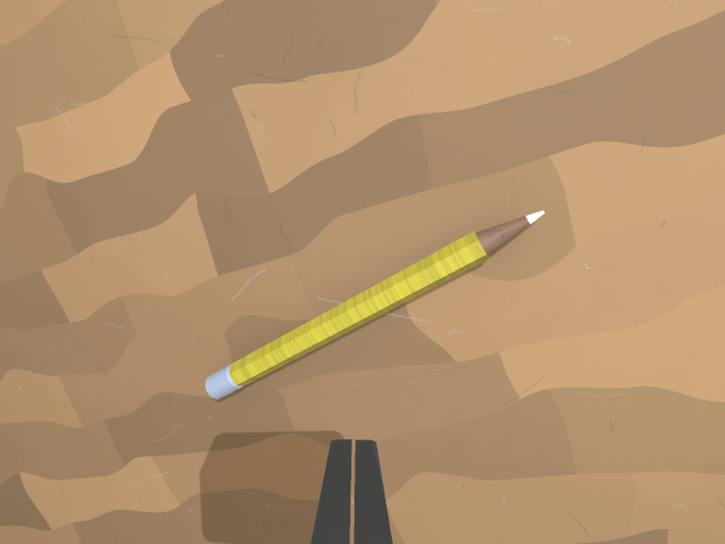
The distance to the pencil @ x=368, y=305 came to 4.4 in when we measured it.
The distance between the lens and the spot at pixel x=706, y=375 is 4.1 in.
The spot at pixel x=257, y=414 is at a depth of 5.4 in.
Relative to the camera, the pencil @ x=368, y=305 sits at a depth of 4.4 in.
